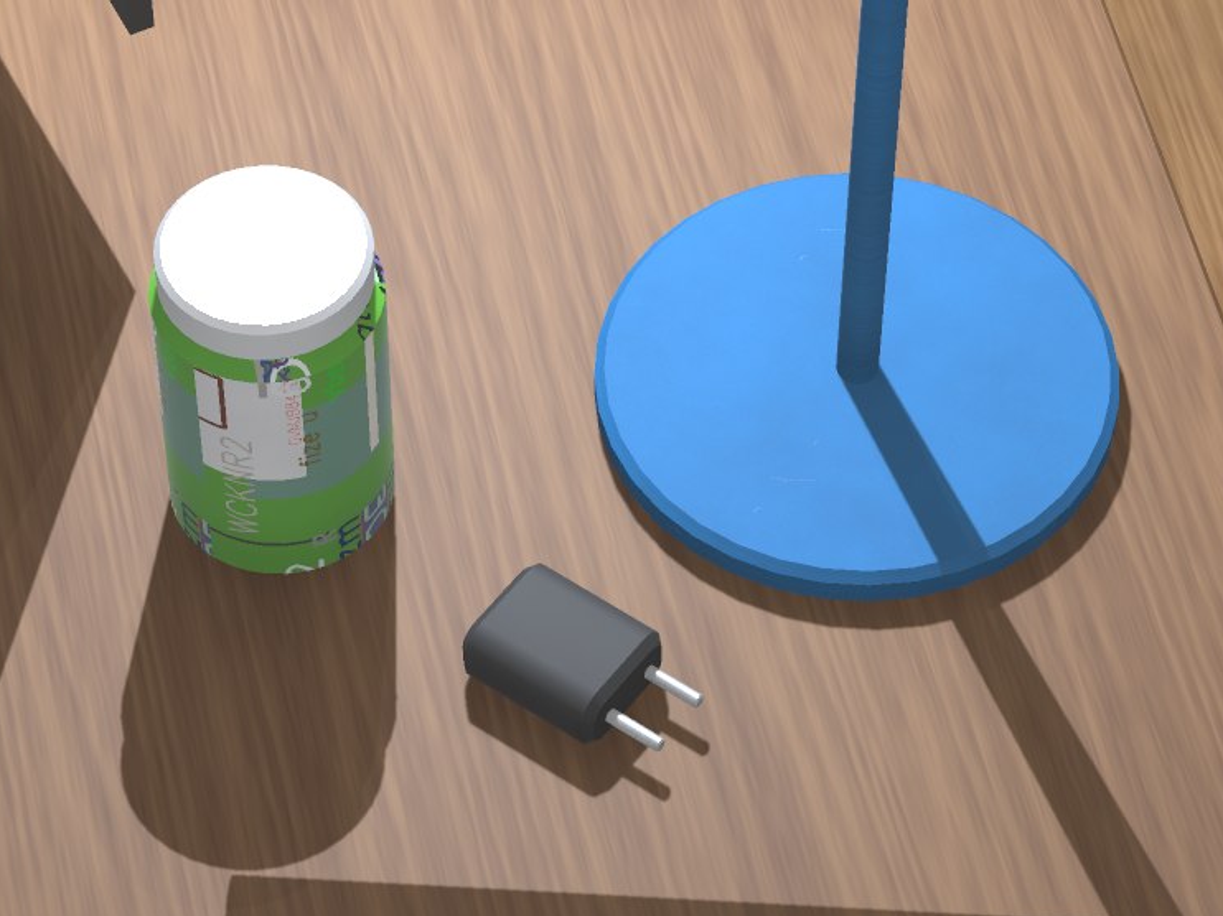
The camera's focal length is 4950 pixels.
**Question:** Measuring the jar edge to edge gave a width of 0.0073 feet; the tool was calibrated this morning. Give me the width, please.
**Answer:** Roughly 0.2 feet. The 0.0073 feet figure must have the wrong number or unit.

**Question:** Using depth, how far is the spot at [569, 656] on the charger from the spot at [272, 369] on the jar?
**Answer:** 0.4 feet

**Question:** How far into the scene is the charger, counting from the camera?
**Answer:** 4.7 feet

